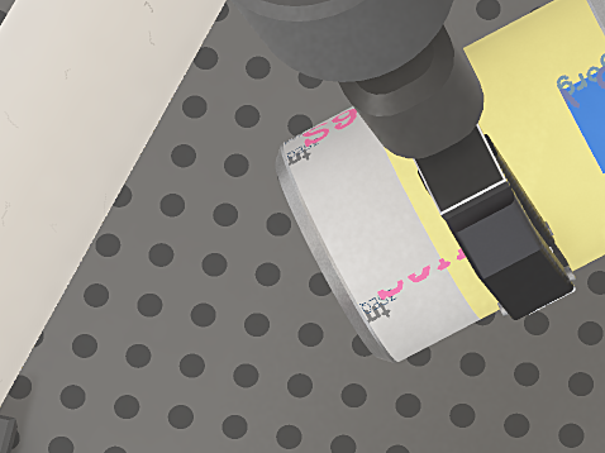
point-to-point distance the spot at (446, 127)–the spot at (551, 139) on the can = 112 millimeters
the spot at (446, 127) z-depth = 1239 millimeters
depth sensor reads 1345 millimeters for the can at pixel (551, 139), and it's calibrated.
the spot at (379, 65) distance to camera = 1207 millimeters
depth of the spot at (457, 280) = 1357 millimeters
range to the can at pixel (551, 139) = 1345 millimeters
